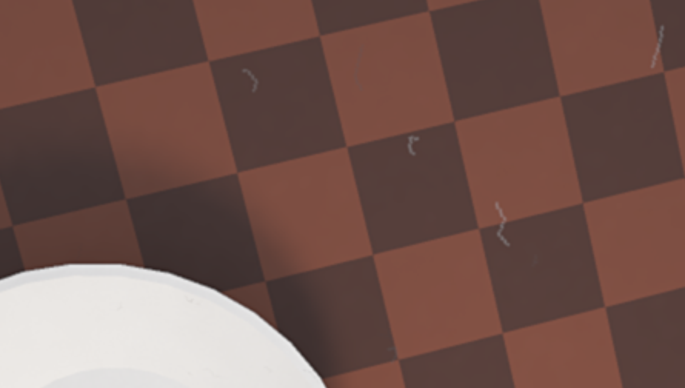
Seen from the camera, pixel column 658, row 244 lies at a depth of 24 cm.
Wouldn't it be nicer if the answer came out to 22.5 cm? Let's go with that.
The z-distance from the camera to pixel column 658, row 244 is 24 cm.
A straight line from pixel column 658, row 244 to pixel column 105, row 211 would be 16.5 cm long.
